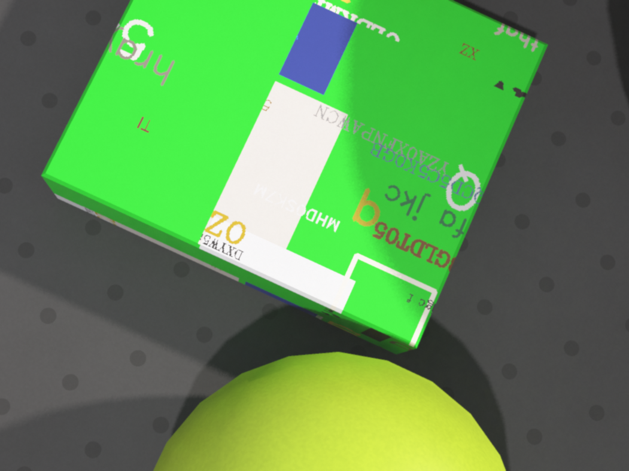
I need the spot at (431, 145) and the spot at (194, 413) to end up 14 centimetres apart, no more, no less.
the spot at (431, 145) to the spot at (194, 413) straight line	8 centimetres
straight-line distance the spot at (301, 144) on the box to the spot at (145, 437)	8 centimetres
